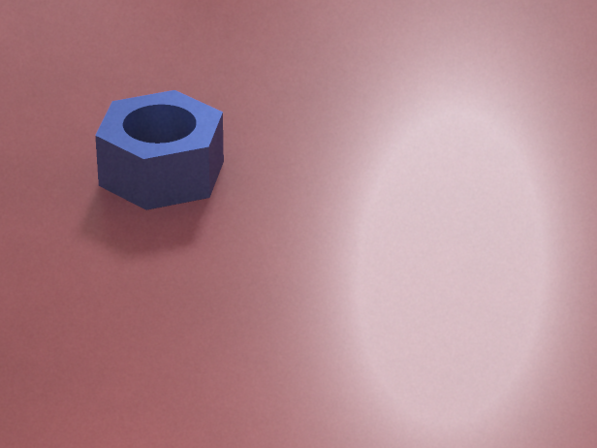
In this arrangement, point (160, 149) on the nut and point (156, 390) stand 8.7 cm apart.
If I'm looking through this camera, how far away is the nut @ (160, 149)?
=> Depth: 54.1 cm.
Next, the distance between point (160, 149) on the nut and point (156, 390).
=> Based on your figure, 8.7 cm.
